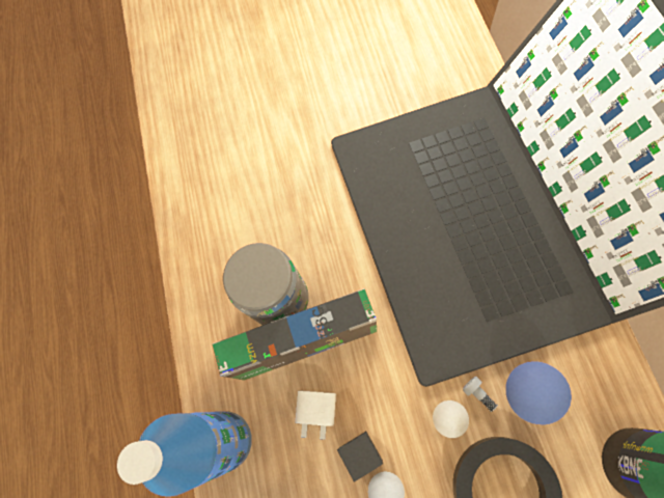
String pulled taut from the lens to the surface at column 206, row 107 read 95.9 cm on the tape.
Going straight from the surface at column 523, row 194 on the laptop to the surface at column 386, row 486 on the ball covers 52.4 cm.
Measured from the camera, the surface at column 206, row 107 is 95.9 cm away.
